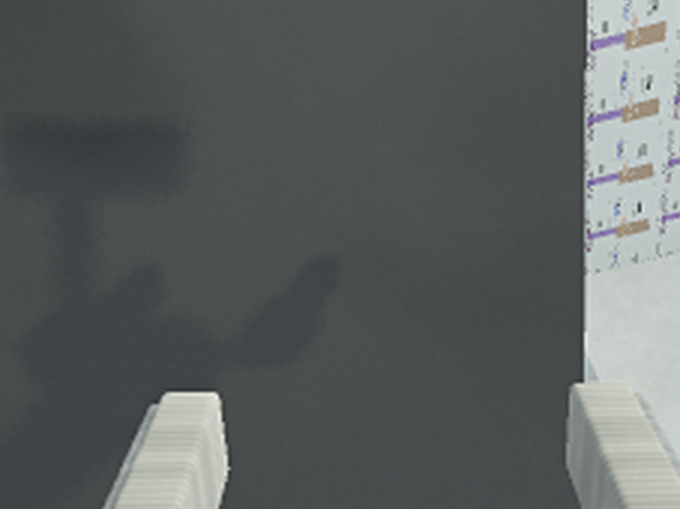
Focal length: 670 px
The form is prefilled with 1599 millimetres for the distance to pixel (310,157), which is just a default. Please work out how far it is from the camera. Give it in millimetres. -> 275 millimetres.
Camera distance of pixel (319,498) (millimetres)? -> 508 millimetres.
